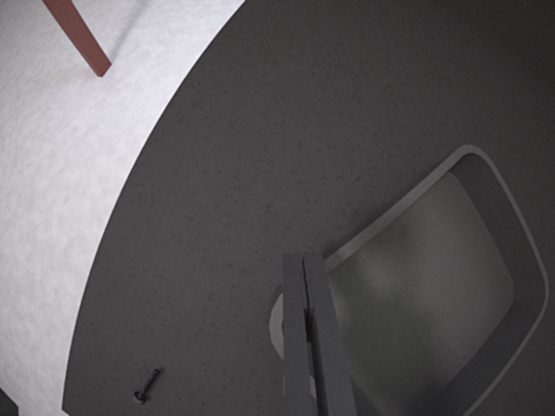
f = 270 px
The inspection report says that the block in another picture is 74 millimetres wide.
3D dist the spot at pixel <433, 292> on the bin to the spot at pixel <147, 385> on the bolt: 283 millimetres
